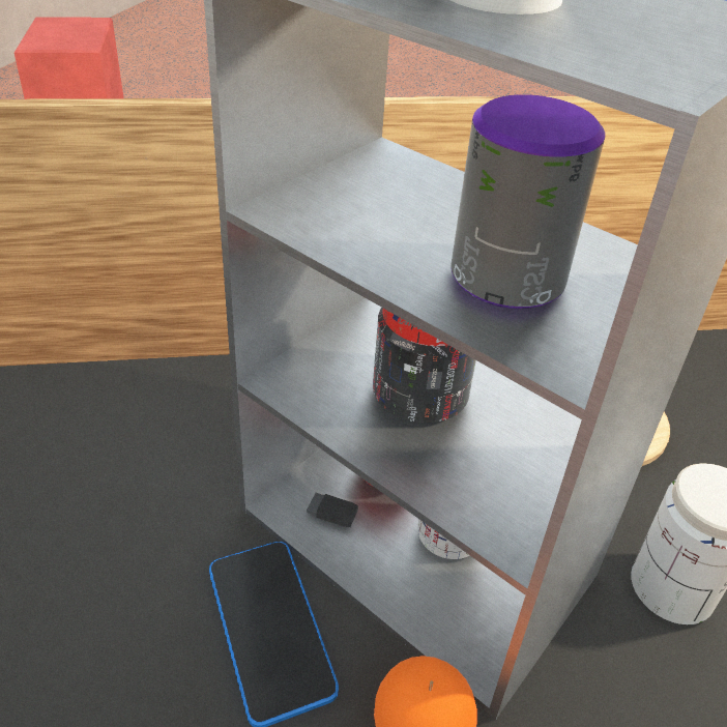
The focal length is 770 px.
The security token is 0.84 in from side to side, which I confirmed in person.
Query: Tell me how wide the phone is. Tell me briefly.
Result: Width-wise, the phone comes in at 2.9 in.
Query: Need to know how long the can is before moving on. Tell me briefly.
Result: The overall length of the can works out to 4.9 in.
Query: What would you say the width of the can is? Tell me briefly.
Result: In reality, the can is 2.8 in wide.
